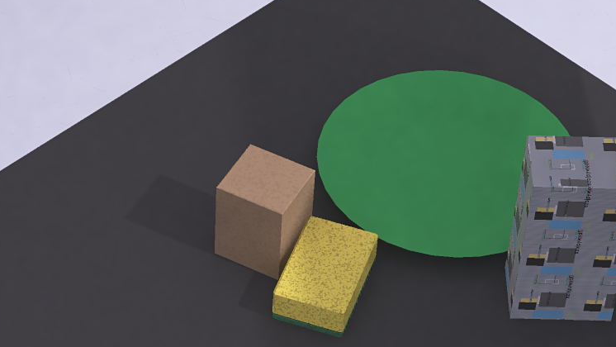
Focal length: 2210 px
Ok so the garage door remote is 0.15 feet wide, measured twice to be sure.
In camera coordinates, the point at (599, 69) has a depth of 11 feet.
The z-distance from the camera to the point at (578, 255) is 6 feet.
